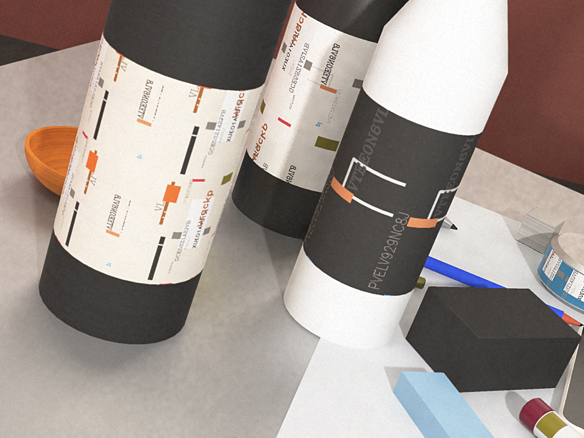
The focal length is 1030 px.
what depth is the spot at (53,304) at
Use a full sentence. Along the camera's viewing axis, the spot at (53,304) is 567 millimetres out.
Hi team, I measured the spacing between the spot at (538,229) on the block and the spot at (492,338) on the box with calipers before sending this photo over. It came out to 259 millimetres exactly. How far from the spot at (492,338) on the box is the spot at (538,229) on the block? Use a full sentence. The 3D distance between the spot at (538,229) on the block and the spot at (492,338) on the box comes to 259 millimetres.
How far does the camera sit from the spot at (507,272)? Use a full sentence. Along the camera's viewing axis, the spot at (507,272) is 760 millimetres out.
